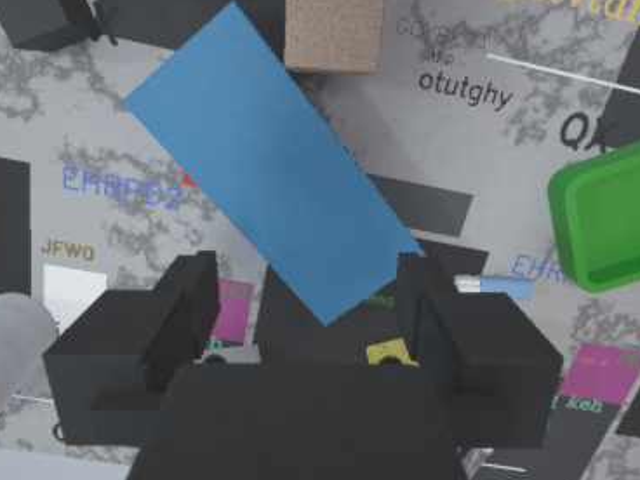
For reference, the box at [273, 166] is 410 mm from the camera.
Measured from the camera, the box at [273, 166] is 410 mm away.
